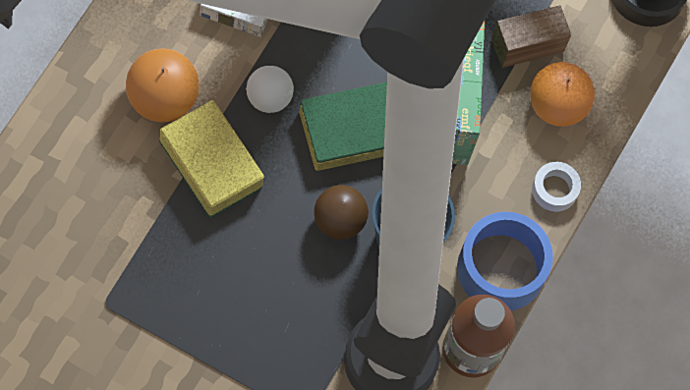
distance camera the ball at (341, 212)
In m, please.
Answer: 2.39
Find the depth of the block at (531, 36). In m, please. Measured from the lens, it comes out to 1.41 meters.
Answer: 1.41
